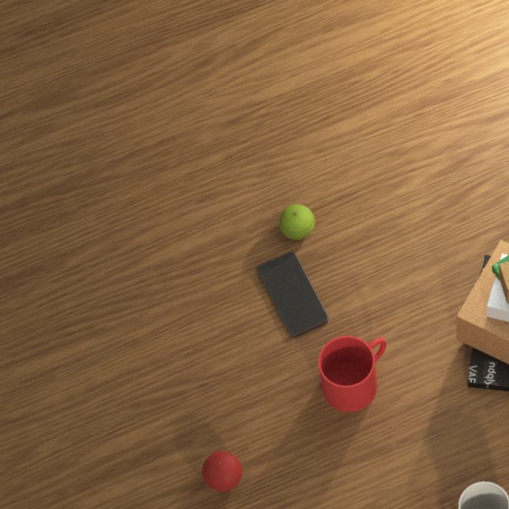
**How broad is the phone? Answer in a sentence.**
The phone has a width of 0.07 m.

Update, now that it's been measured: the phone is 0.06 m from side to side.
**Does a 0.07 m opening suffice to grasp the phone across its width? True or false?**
true

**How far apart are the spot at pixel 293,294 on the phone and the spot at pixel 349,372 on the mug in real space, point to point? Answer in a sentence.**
Between the spot at pixel 293,294 on the phone and the spot at pixel 349,372 on the mug, the distance is 0.14 m.

